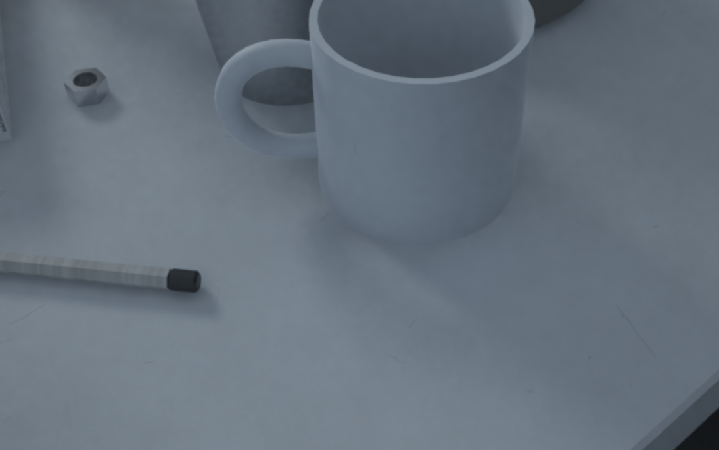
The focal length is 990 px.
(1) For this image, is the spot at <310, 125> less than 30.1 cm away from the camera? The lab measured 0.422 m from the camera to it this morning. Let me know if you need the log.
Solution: no
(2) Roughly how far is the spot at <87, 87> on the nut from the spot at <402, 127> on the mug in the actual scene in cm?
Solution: 16.8 cm
